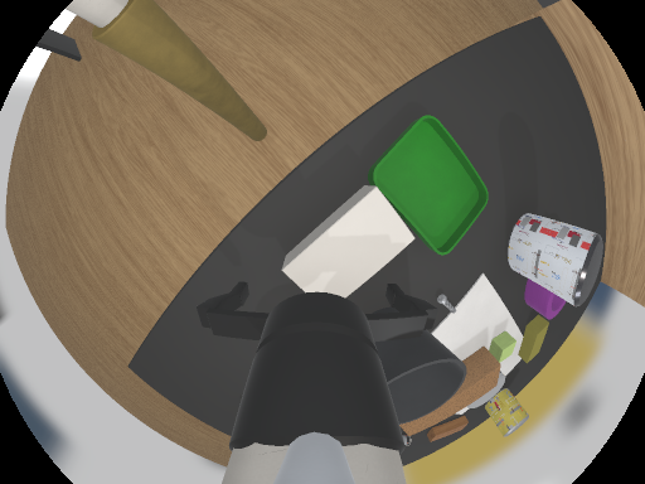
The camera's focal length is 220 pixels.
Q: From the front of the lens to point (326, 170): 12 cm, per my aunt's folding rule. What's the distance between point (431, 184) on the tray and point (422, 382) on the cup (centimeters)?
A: 14
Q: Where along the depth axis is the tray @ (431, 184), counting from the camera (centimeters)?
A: 12
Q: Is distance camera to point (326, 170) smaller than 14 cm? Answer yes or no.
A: Yes.
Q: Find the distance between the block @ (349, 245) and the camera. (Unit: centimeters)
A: 11
